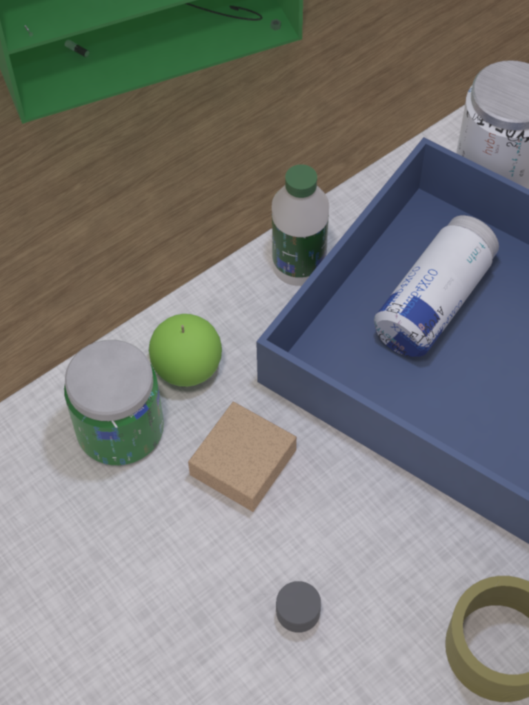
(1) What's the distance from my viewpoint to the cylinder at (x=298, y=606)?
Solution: about 1.066 m
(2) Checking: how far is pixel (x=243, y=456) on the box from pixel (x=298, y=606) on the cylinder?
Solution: about 0.149 m
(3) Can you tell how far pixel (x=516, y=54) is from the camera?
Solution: about 2.381 m
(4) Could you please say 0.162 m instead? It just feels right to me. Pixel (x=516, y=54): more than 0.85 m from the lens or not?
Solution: yes
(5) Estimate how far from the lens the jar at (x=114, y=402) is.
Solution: about 1.084 m
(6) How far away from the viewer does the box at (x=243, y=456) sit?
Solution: about 1.134 m
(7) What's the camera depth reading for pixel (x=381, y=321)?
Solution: about 1.189 m
